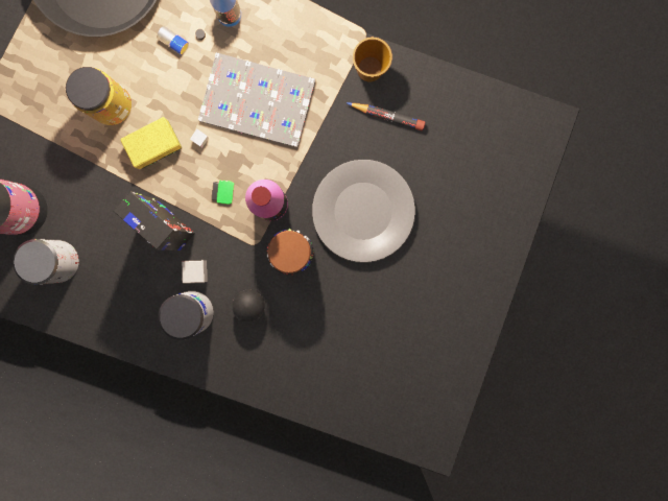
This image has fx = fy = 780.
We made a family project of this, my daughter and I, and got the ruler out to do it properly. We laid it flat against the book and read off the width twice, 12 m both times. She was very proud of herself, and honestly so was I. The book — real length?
18 centimetres
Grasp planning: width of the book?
I think there's been a mix-up: it looks like 12 centimetres, not 12 m.
